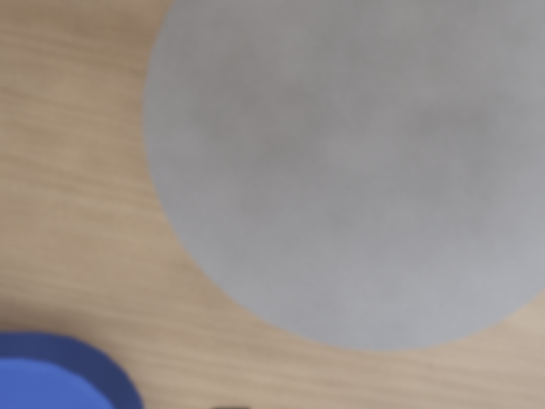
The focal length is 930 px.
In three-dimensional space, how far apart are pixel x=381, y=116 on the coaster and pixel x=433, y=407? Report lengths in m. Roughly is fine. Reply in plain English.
About 0.07 m.
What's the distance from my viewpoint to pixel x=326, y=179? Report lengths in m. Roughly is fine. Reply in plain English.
About 0.19 m from the camera.
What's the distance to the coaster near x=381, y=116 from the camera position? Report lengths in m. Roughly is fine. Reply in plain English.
It's about 0.18 m away.
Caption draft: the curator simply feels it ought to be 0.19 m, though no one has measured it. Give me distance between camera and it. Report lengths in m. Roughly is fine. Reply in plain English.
The camera is 0.18 m from the coaster near x=381, y=116.
